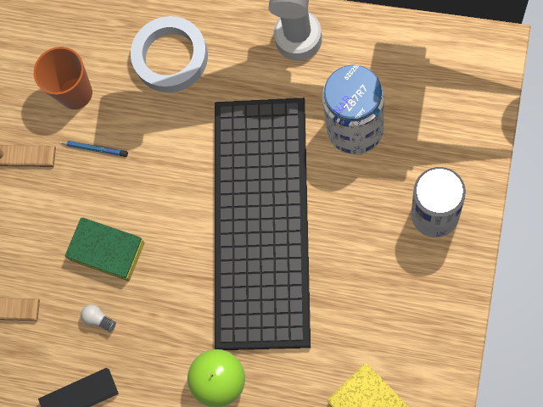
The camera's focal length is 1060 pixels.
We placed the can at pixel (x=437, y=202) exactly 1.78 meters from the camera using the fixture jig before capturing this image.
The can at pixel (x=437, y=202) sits 1.78 meters from the camera.
